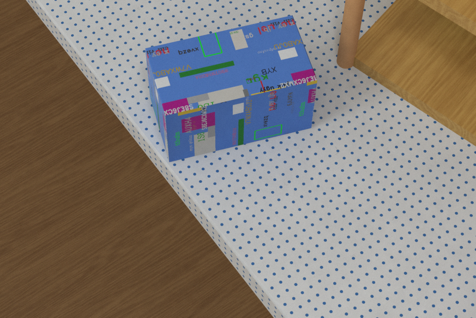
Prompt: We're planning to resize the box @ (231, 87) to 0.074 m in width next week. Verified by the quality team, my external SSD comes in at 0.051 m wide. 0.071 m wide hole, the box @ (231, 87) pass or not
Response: No

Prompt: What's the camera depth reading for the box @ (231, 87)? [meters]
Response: The box @ (231, 87) is at a depth of 0.916 m.

